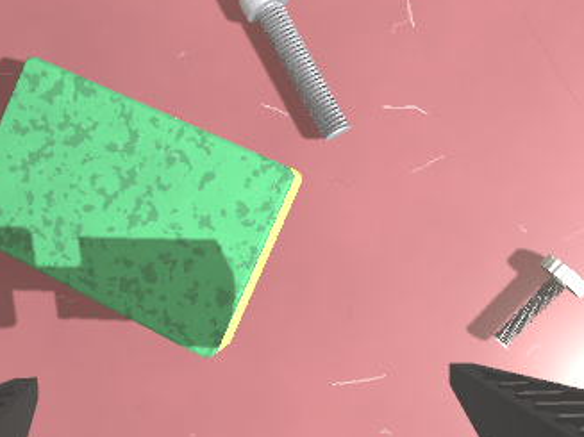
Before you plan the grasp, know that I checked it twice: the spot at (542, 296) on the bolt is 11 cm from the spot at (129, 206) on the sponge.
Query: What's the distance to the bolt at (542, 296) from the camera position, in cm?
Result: 20.2 cm.
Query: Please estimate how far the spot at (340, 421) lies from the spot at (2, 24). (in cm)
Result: 16.1 cm.
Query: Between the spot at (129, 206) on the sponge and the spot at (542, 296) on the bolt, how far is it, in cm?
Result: 11 cm.
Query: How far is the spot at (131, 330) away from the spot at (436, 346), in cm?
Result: 8.8 cm.
